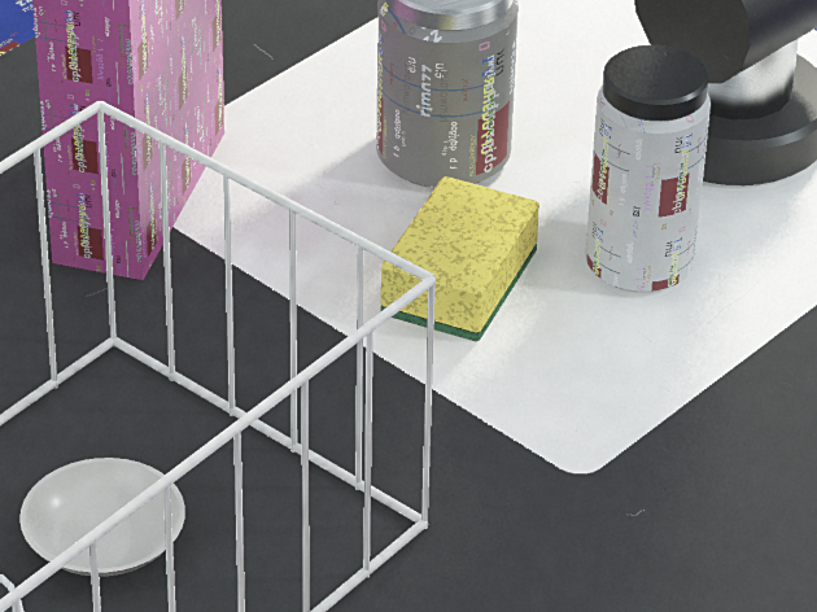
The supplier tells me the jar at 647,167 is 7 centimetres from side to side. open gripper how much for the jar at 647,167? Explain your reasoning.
Physical span = 7.0 cm (given)
Answer: 7.0 cm
